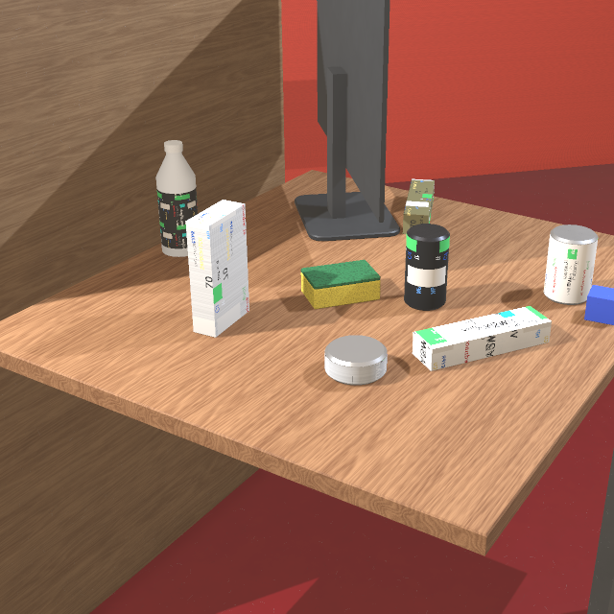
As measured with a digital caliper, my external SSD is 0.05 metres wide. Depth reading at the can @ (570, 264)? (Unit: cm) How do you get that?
Actual size ≈ 7.2 cm
Opposite edges: (546, 262), (593, 267)
Apparent size = √((593 - 546)² + (267 - 262)²) = 47 px
Focal length ≈ 970 px
Depth = focal length × actual size / apparent size = 970 × 7.2 / 47 = 148.6 cm
